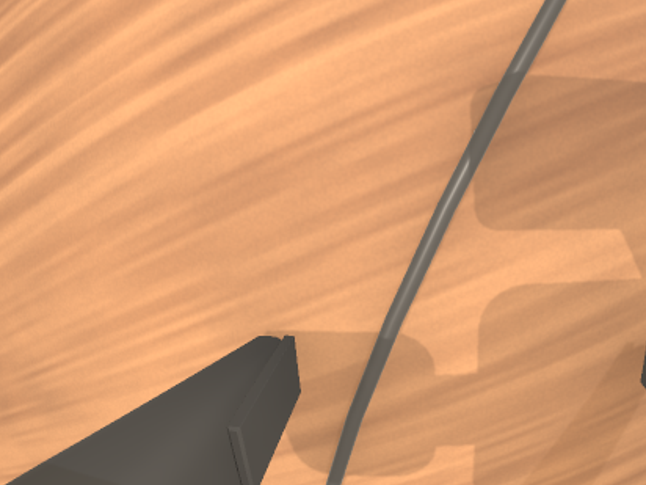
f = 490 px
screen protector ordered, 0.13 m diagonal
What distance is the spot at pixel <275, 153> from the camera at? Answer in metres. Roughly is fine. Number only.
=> 0.09
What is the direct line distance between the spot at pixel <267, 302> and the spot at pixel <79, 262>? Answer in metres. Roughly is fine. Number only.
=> 0.05
